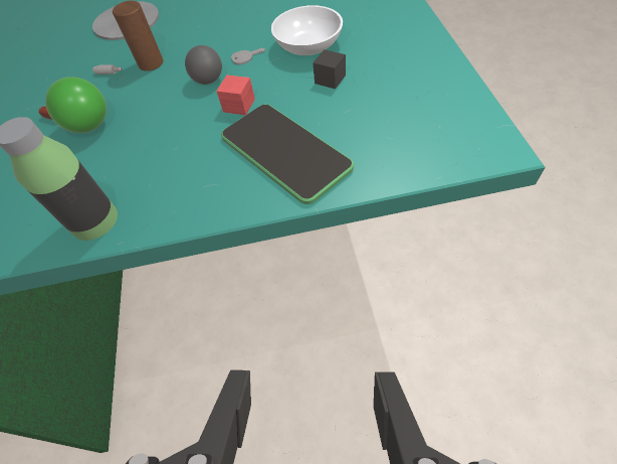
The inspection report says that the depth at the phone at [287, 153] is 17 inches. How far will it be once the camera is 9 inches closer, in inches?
8 inches.

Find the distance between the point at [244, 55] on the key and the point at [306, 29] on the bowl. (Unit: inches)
3.8 inches.

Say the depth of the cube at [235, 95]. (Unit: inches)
18.2 inches.

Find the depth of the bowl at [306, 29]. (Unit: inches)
22.2 inches.

